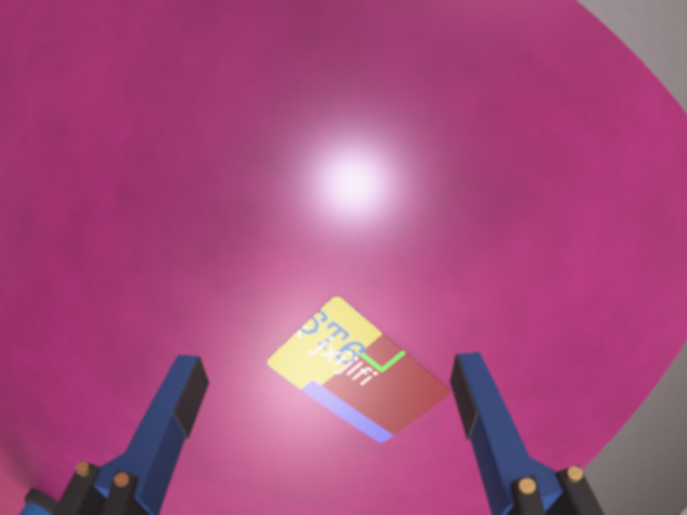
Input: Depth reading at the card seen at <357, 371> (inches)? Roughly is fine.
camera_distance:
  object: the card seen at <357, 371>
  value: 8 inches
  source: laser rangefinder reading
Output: 8 inches
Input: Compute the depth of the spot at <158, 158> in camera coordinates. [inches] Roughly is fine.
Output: About 7 inches
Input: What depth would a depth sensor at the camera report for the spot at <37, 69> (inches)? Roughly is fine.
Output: About 6 inches
